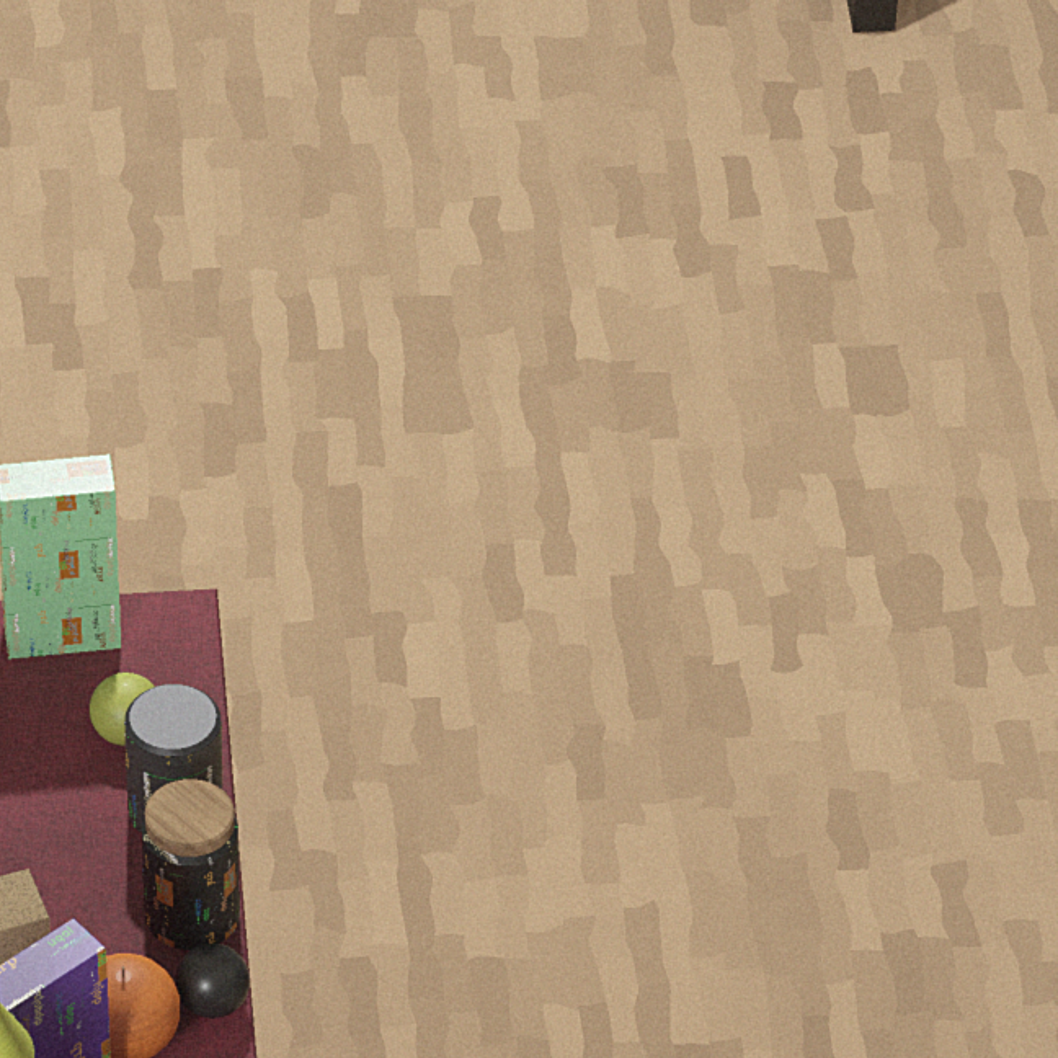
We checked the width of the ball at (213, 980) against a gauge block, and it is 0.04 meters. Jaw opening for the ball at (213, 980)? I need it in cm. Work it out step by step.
Real span ≈ 4.0 cm (as stated)
No estimate is needed, so the answer is 4.0 cm.
